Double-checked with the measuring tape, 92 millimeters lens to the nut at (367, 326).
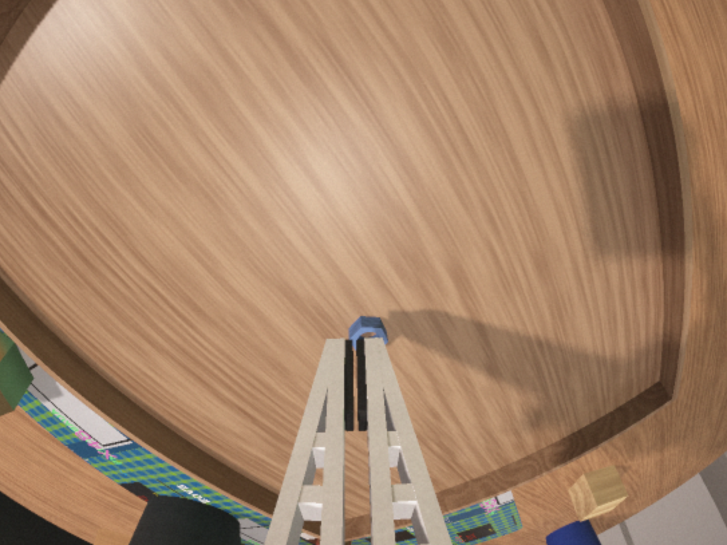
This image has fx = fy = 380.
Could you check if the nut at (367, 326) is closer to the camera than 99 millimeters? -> Yep
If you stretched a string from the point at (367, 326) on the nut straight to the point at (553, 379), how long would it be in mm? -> I get 75 millimeters.
